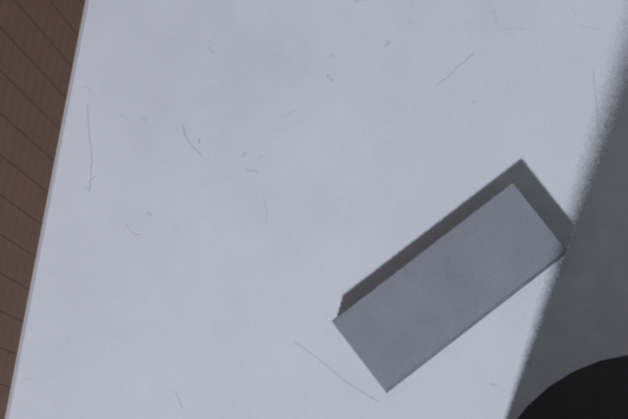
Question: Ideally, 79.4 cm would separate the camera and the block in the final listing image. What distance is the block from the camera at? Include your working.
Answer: True size ≈ 8.6 cm
Edge pixels: (359, 356), (540, 217)
Apparent size = √((540 - 359)² + (356 - 217)²) = 228 px
Focal length ≈ 1950 px
Depth = focal length × true size / apparent size = 1950 × 8.6 / 228 = 73.6 cm
